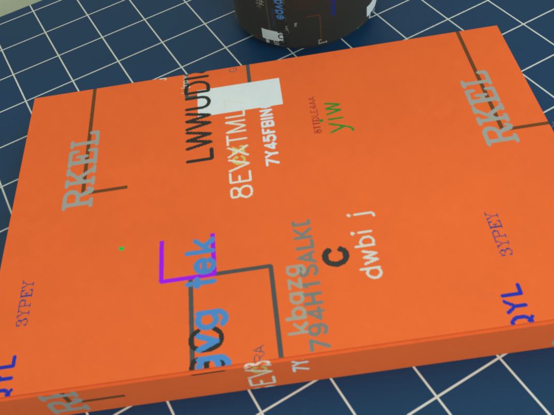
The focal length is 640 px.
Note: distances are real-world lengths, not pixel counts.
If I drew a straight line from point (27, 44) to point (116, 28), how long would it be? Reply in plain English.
A string stretched from point (27, 44) to point (116, 28) would measure 5.1 centimeters.

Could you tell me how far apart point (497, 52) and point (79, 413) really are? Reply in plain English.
Point (497, 52) and point (79, 413) are 22.3 centimeters apart.

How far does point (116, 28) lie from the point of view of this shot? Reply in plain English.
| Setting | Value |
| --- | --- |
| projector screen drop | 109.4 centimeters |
Measured from the camera, point (116, 28) is 35.5 centimeters away.

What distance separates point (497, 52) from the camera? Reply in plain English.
The camera is separated from point (497, 52) by 28 centimeters.

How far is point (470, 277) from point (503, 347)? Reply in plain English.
Straight-line distance, point (470, 277) to point (503, 347): 2.5 centimeters.

